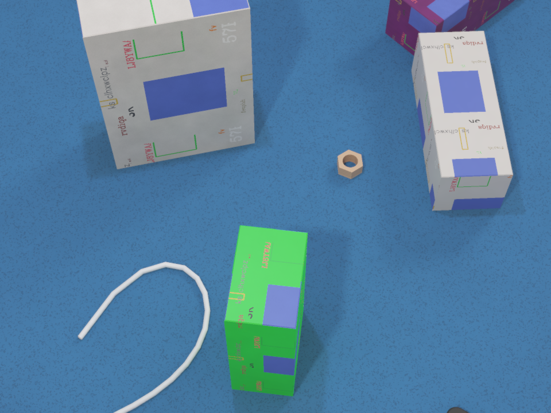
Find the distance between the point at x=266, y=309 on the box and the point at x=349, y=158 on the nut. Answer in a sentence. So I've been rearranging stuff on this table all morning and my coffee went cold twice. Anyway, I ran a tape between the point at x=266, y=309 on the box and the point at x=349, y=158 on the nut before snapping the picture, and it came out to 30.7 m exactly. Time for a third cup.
About 30.7 cm, going by the photo. Is 30.7 m a typo?
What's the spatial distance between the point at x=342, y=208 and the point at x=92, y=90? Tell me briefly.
Somewhere around 32.3 cm.
